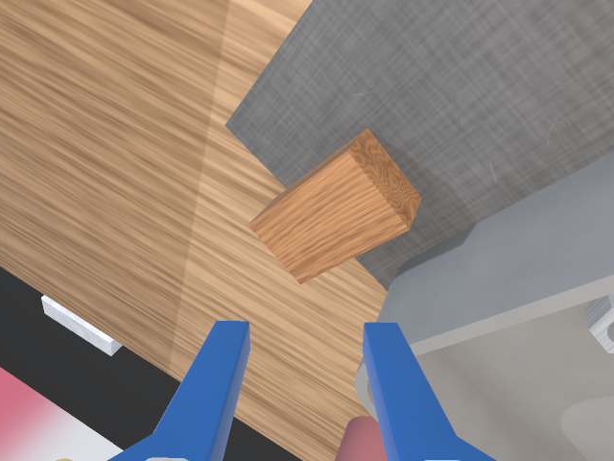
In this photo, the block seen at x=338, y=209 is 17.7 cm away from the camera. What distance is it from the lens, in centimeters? 17.7 cm from the camera.
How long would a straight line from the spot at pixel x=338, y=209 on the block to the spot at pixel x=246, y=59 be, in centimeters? I get 8.6 cm.
